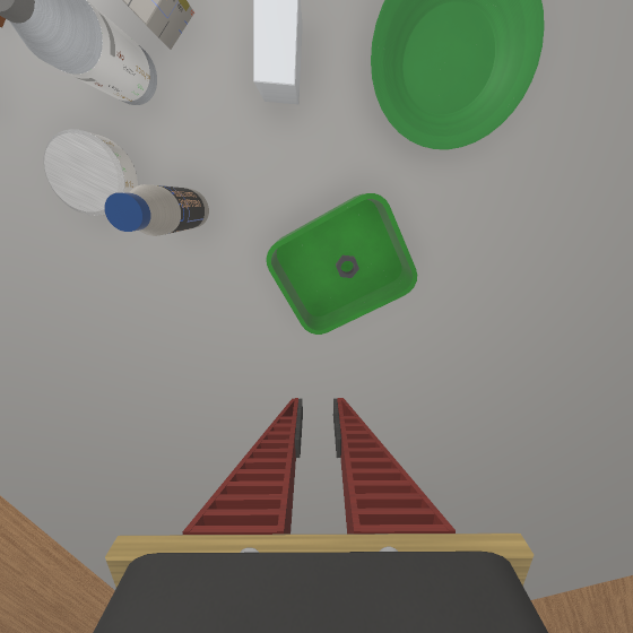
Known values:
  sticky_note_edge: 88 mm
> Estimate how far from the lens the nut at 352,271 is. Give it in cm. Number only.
37.9
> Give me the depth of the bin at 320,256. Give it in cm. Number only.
38.3
